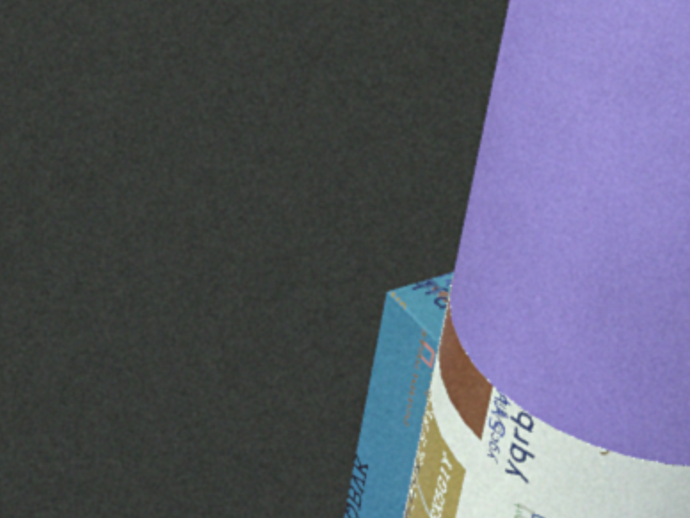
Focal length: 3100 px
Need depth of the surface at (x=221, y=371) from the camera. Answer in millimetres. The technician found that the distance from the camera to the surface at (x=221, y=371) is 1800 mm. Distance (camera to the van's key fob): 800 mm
1800 mm
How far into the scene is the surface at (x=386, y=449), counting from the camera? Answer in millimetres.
Roughly 797 mm
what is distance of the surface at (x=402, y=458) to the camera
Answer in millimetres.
Roughly 792 mm
